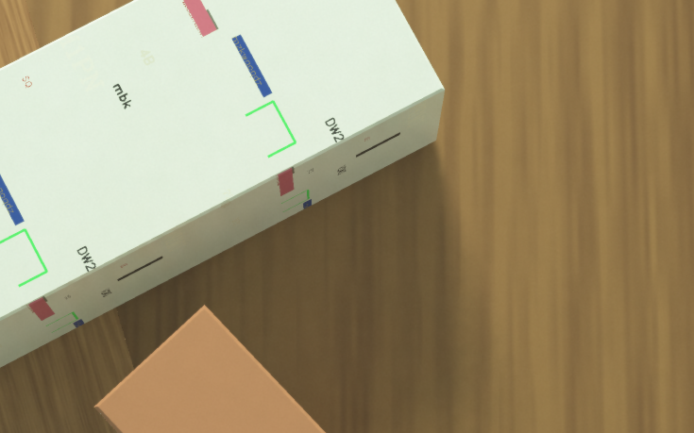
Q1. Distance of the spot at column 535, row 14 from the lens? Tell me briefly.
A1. Looks like 31.9 inches.

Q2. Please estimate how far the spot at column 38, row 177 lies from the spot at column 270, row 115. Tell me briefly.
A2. Somewhere around 2.9 inches.

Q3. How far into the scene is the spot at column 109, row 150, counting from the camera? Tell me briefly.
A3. Close to 28.6 inches.

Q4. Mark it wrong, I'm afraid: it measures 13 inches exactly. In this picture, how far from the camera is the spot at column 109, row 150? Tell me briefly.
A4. 13 inches from the camera.

